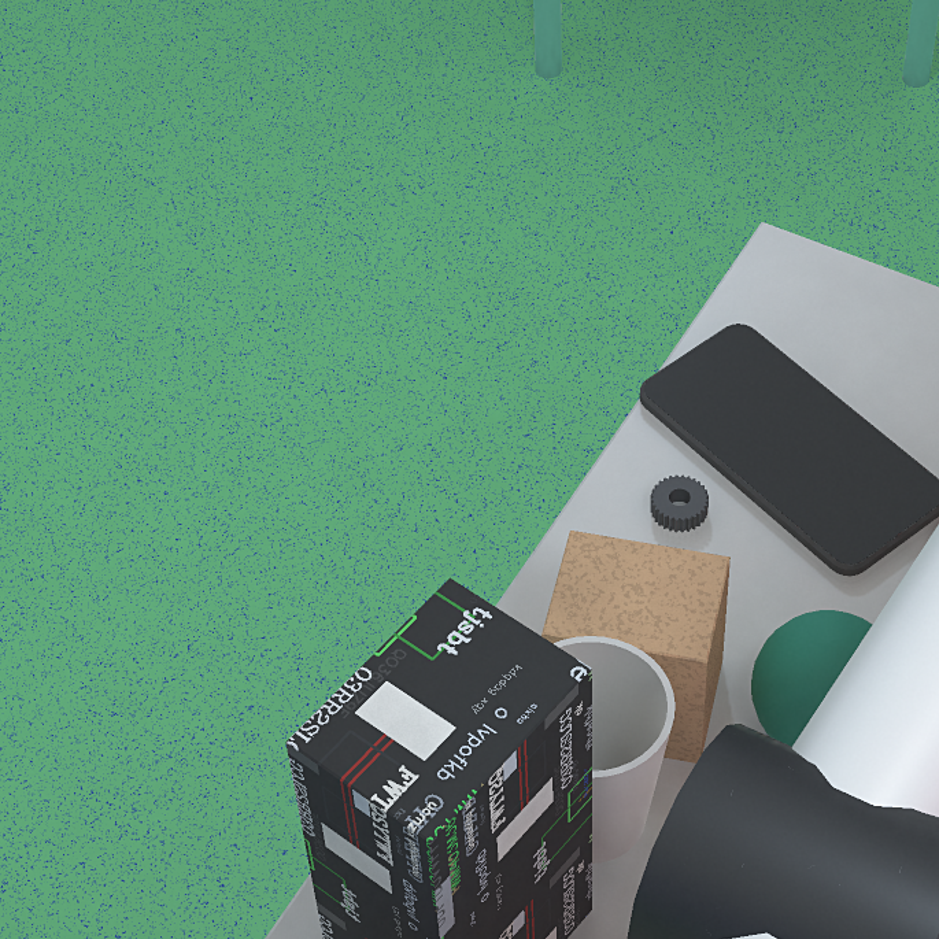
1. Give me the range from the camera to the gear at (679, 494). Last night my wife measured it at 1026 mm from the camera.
The depth is 1026 mm.
